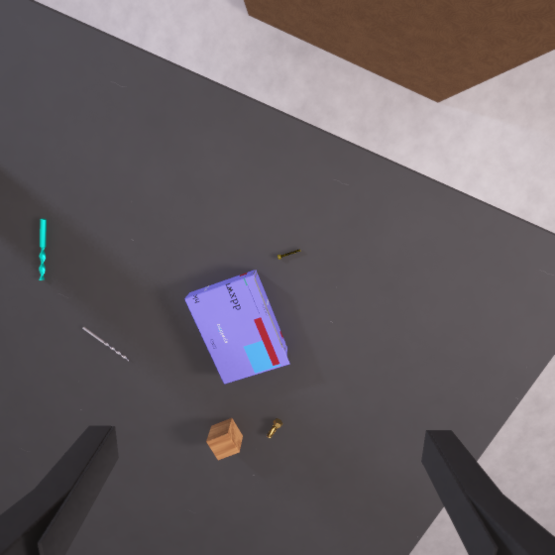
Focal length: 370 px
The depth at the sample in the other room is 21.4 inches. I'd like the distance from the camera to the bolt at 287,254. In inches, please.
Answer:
14.2
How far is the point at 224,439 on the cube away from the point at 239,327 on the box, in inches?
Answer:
5.1
